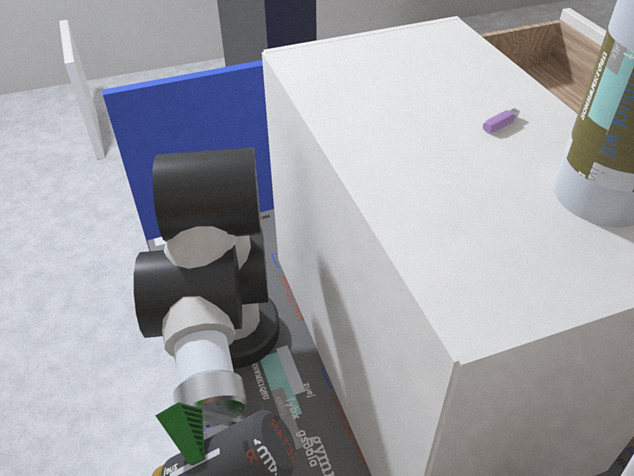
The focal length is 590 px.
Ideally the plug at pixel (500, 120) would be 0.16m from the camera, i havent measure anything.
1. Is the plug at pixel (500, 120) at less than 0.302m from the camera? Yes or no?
no
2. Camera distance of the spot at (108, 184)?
2.39m
